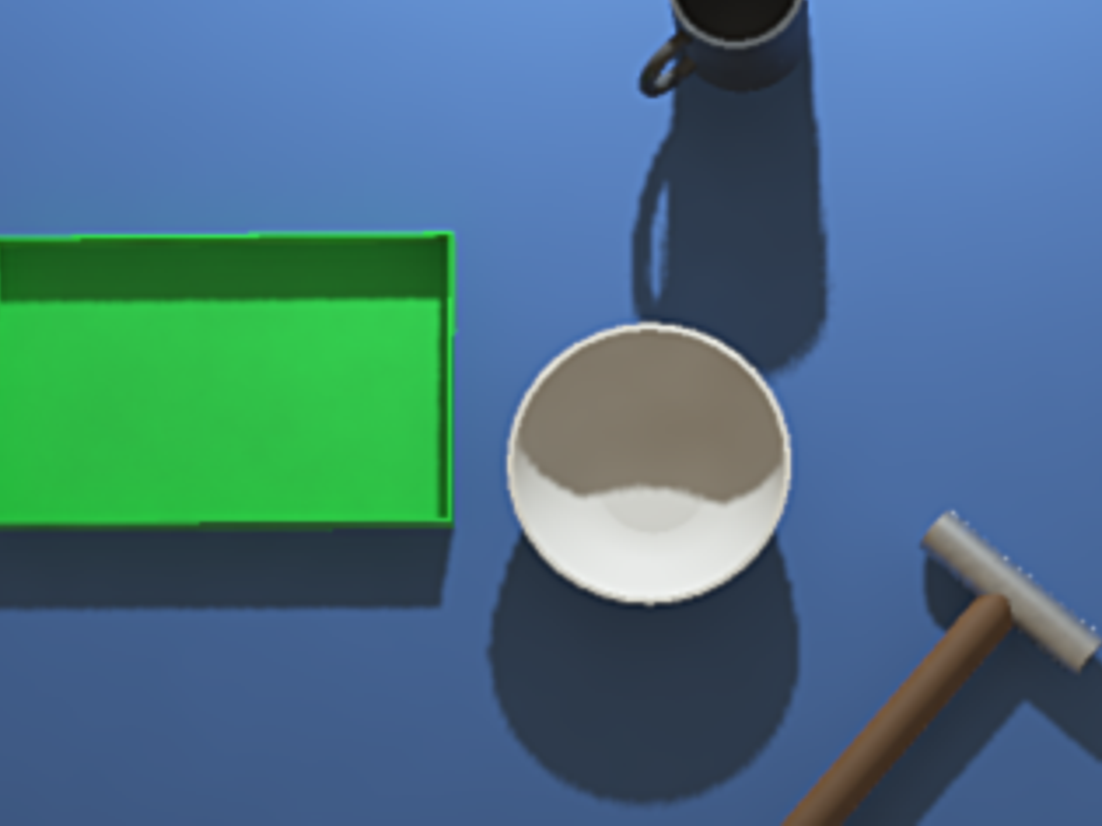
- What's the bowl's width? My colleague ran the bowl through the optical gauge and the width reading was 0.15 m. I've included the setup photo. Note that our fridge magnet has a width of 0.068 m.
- 0.15 m
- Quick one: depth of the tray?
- roughly 3.56 m
